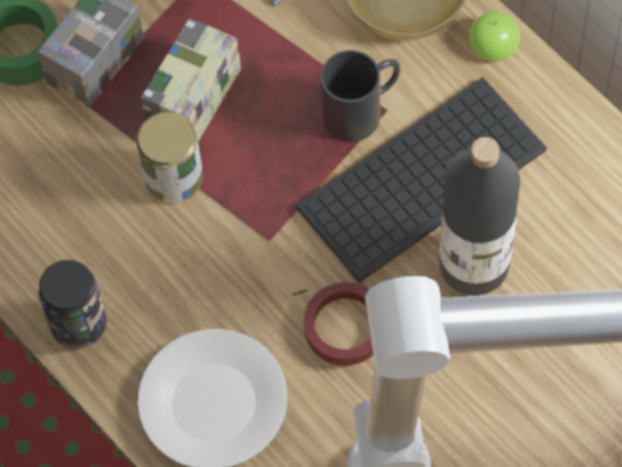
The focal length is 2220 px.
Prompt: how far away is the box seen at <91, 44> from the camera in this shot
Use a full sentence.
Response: In camera coordinates, the box seen at <91, 44> has a depth of 281 centimetres.

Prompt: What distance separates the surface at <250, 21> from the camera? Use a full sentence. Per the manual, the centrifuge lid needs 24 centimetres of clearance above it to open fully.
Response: The surface at <250, 21> is at a depth of 291 centimetres.

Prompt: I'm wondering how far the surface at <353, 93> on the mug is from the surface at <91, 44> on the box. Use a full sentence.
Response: Measured point to point, the surface at <91, 44> on the box and the surface at <353, 93> on the mug are 34 centimetres apart.

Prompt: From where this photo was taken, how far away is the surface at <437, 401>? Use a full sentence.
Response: The distance between the lens and the surface at <437, 401> is 268 centimetres.

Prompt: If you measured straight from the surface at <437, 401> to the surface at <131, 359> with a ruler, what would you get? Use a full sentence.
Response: As the crow flies, the surface at <437, 401> to the surface at <131, 359> is 38 centimetres.

